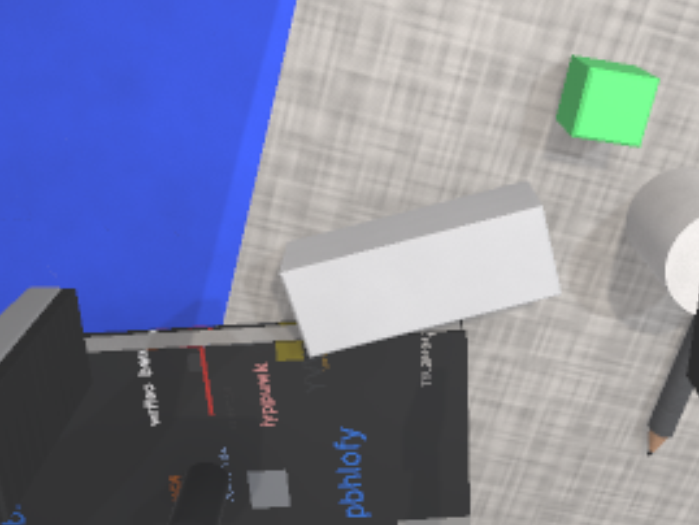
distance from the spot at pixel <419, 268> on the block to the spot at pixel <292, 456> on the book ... 11.3 cm
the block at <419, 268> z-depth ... 26.7 cm
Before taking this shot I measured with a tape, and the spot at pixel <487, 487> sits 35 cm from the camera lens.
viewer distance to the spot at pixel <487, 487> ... 35 cm
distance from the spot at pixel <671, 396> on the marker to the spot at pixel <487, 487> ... 9.7 cm
